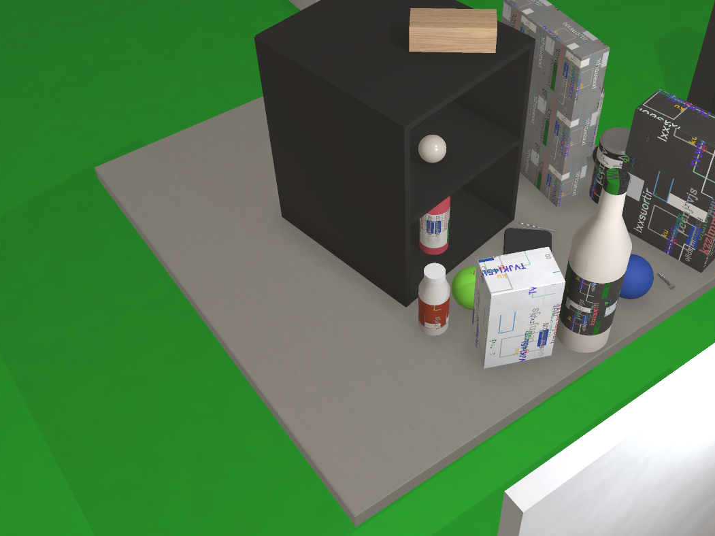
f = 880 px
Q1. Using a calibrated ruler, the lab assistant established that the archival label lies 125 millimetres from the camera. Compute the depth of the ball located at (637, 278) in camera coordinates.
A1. 1254 millimetres

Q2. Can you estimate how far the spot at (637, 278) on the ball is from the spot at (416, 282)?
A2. 322 millimetres

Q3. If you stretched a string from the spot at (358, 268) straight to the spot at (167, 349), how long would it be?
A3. 946 millimetres

